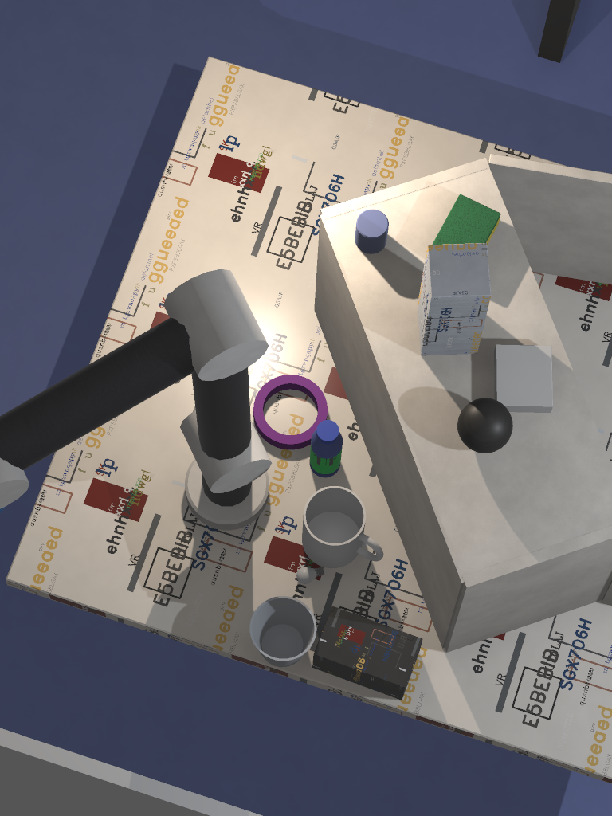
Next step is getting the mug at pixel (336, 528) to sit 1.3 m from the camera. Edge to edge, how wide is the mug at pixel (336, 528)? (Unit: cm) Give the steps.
Depth ≈ 324.7 cm
Edge pixels: (302, 532), (365, 521)
Size in pixels = sqrt((365 - 302)^2 + (532 - 521)^2) = 64 px
Focal length ≈ 2440 px
Real size = depth * size in pixels / focal length = 324.7 * 64 / 2440 = 8.5 cm
